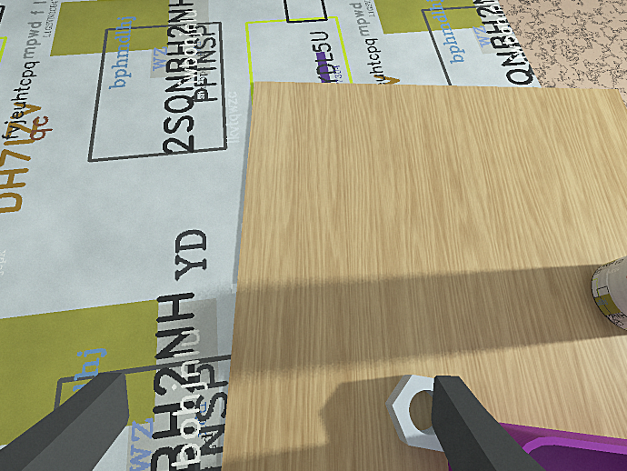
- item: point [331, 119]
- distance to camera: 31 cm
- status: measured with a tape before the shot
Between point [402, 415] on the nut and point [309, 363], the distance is 7 cm.
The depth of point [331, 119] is 31 cm.
